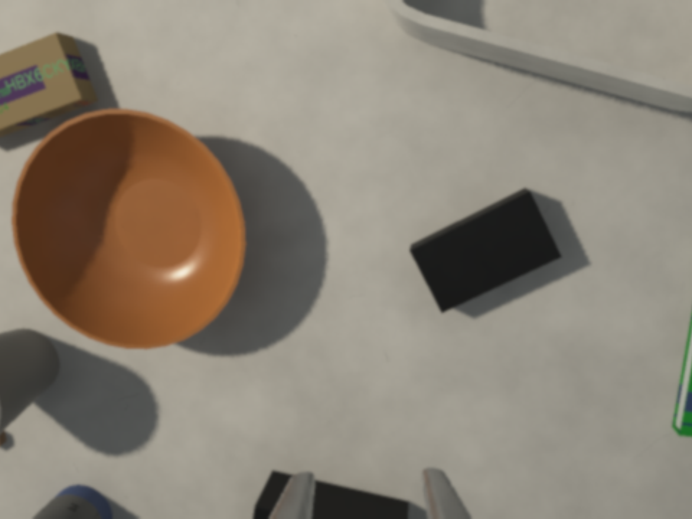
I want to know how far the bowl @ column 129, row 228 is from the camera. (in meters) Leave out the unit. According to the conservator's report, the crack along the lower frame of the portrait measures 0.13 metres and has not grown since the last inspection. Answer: 0.483
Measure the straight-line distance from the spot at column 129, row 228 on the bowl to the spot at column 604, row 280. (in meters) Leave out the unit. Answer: 0.351
